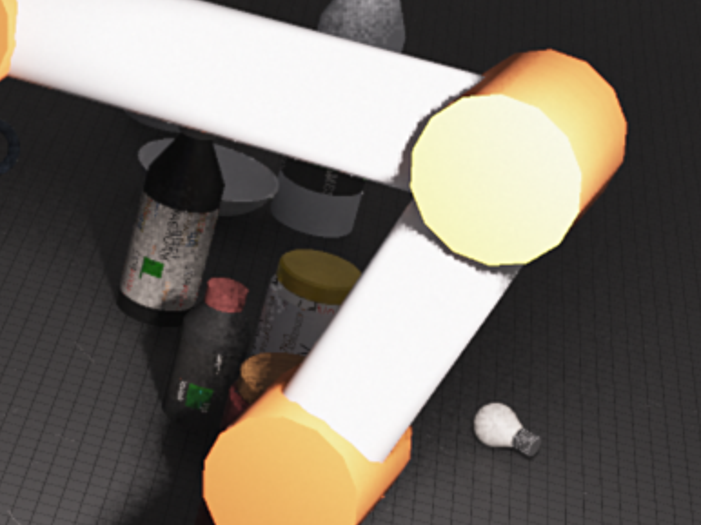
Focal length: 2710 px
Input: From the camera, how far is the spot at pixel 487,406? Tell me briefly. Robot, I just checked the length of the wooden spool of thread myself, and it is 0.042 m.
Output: The camera sees the spot at pixel 487,406 at a depth of 2.1 m.
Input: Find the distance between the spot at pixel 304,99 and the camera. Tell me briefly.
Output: The spot at pixel 304,99 is at a depth of 1.58 m.
